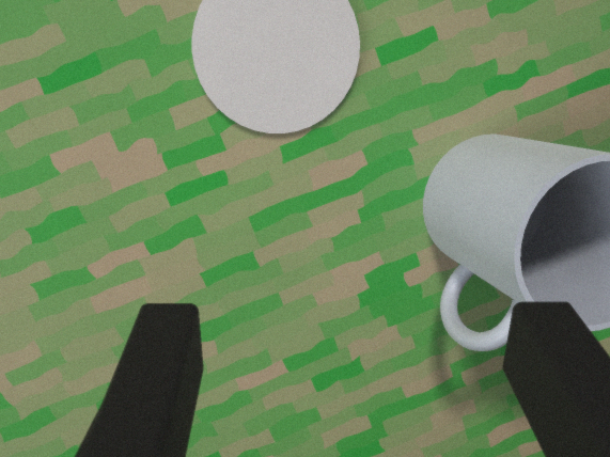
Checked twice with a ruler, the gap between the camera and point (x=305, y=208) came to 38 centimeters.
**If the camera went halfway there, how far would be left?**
19 centimeters.

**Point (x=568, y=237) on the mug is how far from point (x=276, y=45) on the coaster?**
20.2 centimeters.

